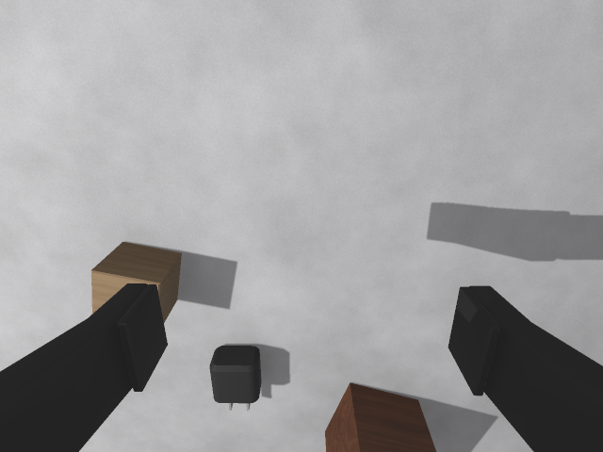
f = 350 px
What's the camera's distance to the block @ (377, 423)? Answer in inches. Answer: 9.1 inches
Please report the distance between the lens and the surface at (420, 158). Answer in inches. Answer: 7.6 inches
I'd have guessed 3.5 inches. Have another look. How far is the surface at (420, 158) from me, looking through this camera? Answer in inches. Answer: 7.6 inches
